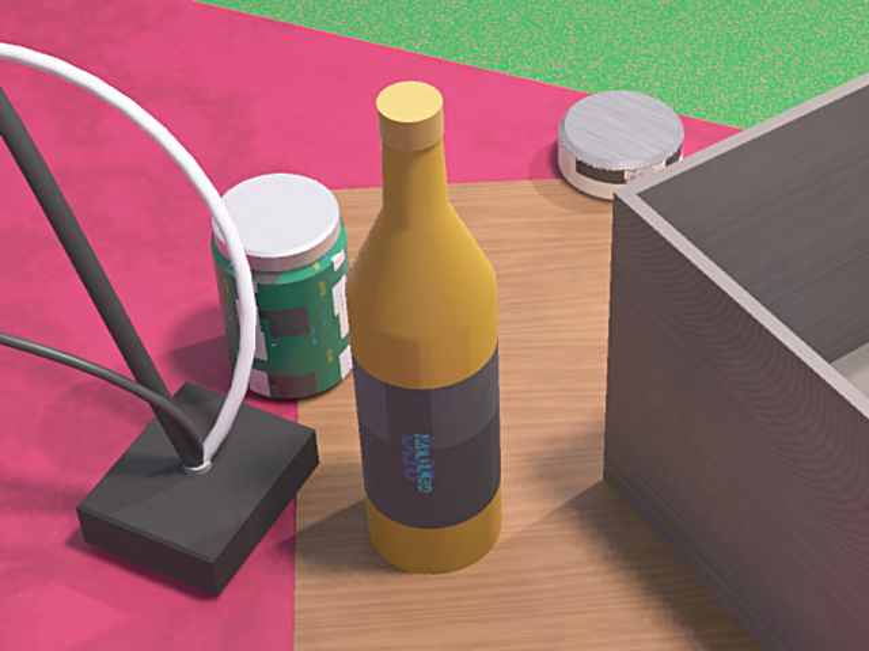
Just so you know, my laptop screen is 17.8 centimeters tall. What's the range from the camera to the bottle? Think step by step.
Physical span ≈ 7.4 cm
Edge pixels: (349, 330), (497, 325)
Span in the image = √((497 − 349)² + (330 − 325)²) = 148 px
Focal length ≈ 1870 px
Depth = focal length × physical span / span in the image = 1870 × 7.4 / 148 = 93.5 cm
